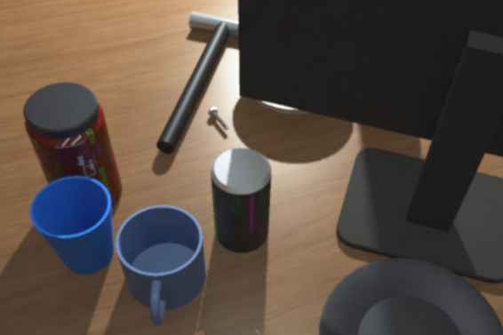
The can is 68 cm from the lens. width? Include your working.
Depth = 68.0 cm (given)
Endpoints: (212, 200), (269, 200)
Size in pixels = 269 − 212 = 57 px
Focal length ≈ 610 px
Physical size = depth × size in pixels / focal length = 68.0 × 57 / 610 = 6.4 cm
